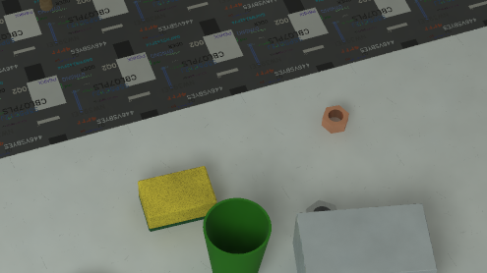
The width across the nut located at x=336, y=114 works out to 0.03 meters.
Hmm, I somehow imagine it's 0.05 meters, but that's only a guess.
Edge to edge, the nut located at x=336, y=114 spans 0.03 meters.
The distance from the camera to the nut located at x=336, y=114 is 1.66 meters.
